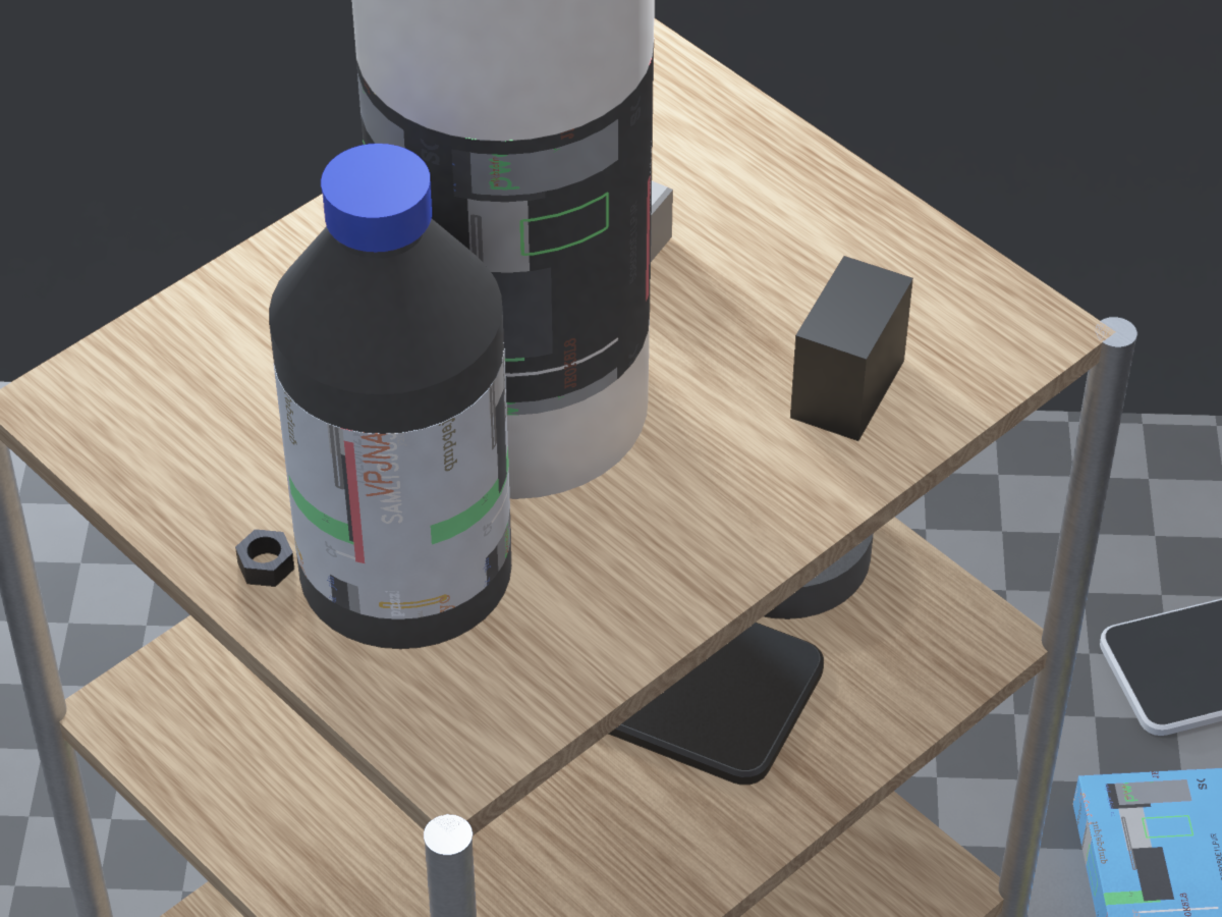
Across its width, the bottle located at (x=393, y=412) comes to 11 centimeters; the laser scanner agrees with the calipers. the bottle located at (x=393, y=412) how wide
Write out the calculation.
Real size = 11.0 cm (as stated)
No estimate is needed, so the answer is 11.0 cm.
